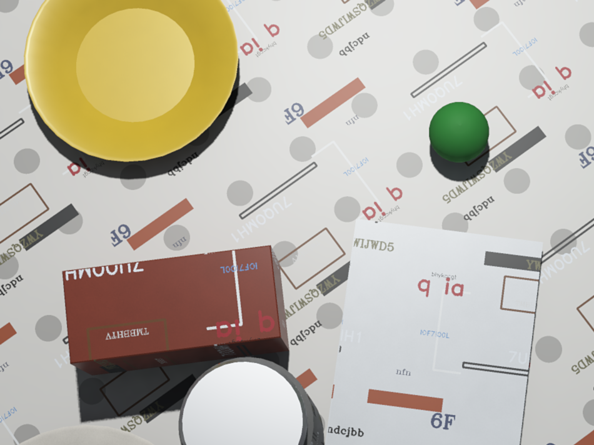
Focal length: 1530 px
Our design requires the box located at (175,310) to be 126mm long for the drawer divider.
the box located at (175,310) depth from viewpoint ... 1007mm
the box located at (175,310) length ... 142mm
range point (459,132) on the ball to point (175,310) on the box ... 231mm
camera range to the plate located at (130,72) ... 1107mm
